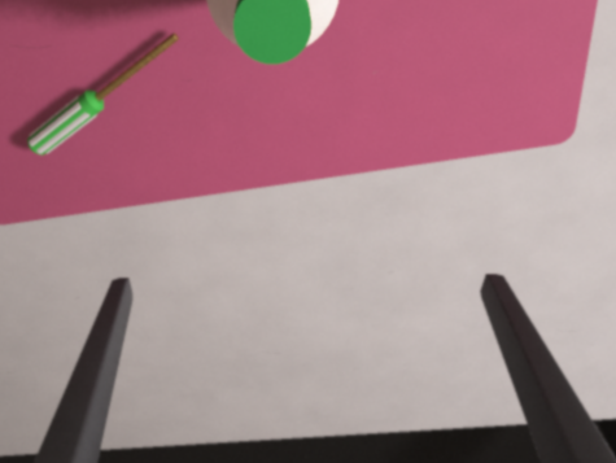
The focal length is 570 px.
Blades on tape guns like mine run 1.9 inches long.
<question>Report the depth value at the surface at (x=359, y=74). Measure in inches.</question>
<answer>14.7 inches</answer>
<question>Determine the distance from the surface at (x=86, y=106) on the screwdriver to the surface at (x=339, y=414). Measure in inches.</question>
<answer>17 inches</answer>
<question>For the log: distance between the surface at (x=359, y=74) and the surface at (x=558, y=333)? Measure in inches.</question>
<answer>13.4 inches</answer>
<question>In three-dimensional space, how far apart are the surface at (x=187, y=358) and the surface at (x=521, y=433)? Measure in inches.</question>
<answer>76.7 inches</answer>
